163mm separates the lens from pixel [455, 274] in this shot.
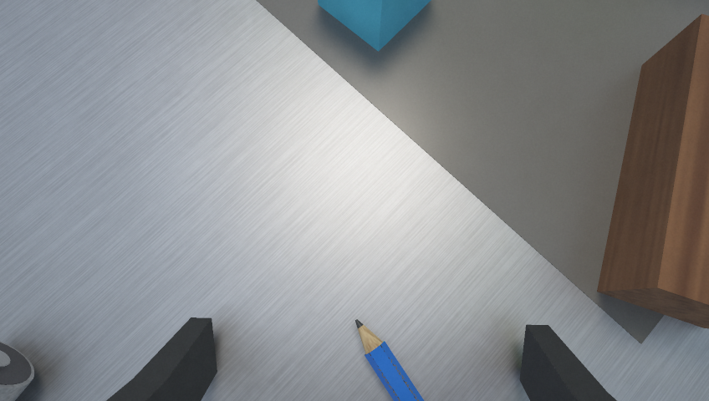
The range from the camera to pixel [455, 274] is 163mm.
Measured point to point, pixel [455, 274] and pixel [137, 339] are 128mm apart.
